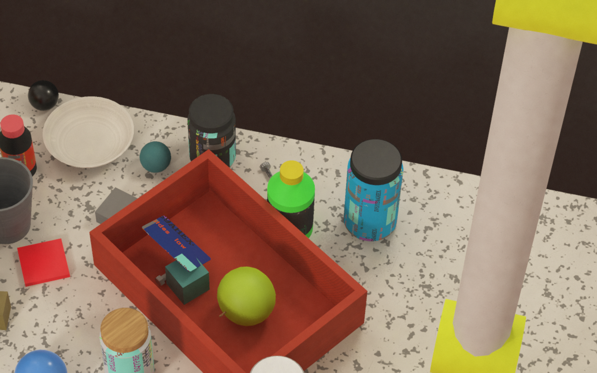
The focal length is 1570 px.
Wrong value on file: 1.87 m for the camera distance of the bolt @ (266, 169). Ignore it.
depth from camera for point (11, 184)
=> 2.07 m
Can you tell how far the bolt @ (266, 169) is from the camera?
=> 2.14 m
